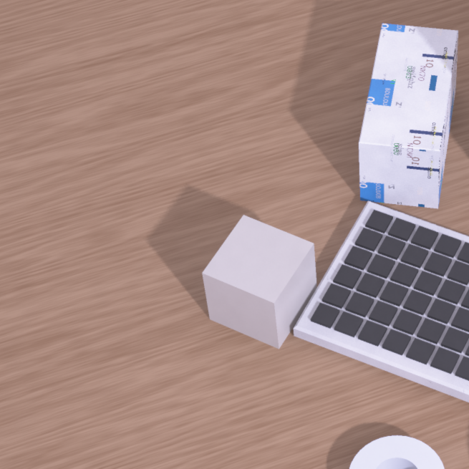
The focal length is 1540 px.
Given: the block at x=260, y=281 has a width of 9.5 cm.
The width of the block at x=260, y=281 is 9.5 cm.
